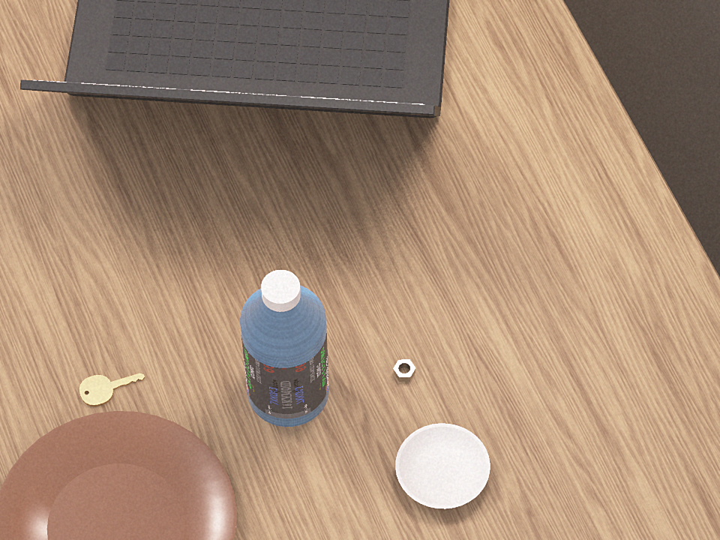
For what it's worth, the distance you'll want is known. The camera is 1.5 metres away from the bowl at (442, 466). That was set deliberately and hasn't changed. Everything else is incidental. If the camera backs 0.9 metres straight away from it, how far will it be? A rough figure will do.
2.4 metres

